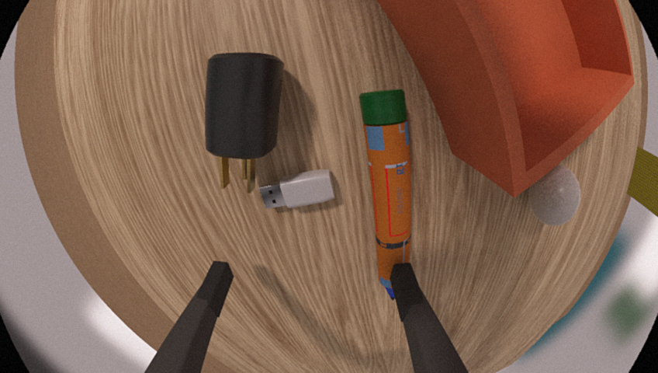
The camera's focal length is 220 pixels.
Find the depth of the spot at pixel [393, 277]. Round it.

It's about 0.1 meters away.

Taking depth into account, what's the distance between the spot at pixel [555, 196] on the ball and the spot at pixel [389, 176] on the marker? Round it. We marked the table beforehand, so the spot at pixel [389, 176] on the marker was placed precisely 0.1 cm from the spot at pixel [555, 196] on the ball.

It looks closer to 0.1 meters, so I'd double-check that 0.1 cm.

